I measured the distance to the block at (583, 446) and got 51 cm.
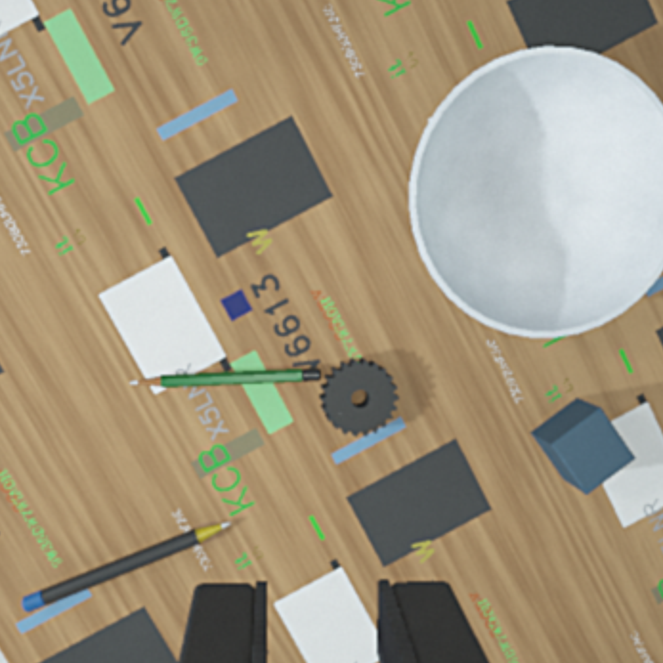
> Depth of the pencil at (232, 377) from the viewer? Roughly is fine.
around 50 cm
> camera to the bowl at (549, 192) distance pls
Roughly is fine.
around 52 cm
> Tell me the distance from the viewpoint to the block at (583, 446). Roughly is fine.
51 cm
